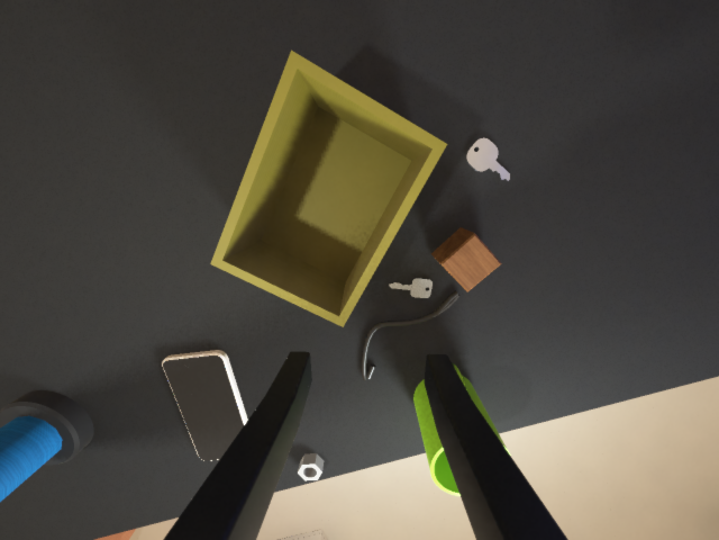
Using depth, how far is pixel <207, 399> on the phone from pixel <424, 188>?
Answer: Around 12in.
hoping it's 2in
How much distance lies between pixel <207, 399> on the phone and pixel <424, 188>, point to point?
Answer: Around 12in.
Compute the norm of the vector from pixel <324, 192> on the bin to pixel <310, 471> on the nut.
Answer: Around 13in.
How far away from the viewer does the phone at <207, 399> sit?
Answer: Around 12in.
